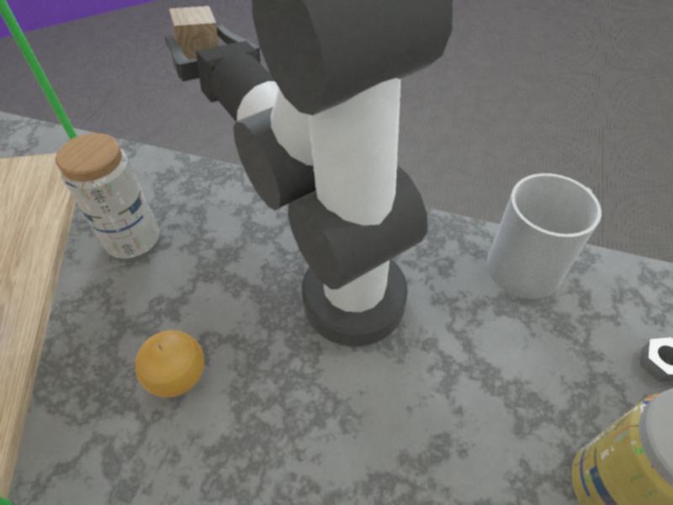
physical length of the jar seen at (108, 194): 15.2 cm
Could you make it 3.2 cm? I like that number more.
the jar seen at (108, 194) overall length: 15.2 cm
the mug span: 14.2 cm
